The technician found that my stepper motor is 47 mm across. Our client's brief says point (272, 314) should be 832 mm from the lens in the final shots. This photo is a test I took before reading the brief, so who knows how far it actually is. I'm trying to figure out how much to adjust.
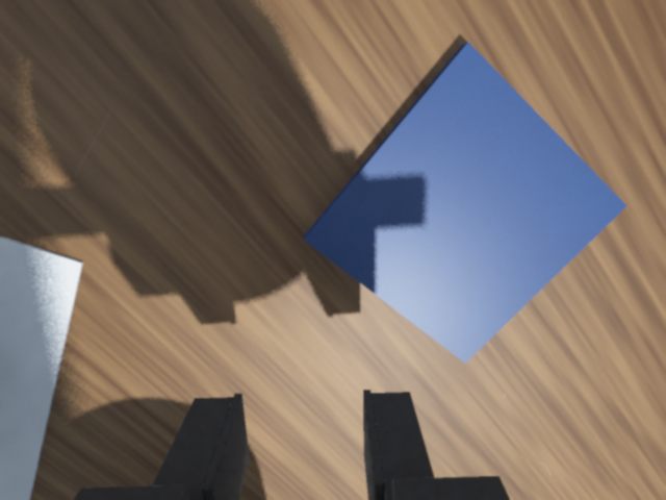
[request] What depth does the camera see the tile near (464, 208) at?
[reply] 136 mm.
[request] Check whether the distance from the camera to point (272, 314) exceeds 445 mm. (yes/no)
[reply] No.
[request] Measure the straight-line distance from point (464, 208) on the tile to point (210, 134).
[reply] 86 mm.
